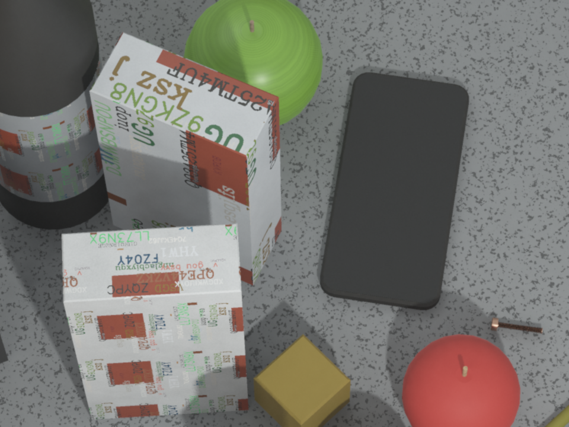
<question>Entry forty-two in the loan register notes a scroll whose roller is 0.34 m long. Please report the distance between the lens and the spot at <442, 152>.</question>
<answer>roughly 1.44 m</answer>
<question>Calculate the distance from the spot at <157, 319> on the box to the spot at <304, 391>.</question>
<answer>roughly 0.13 m</answer>
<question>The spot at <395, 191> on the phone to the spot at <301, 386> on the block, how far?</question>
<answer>roughly 0.15 m</answer>
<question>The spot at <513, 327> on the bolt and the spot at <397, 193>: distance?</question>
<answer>roughly 0.11 m</answer>
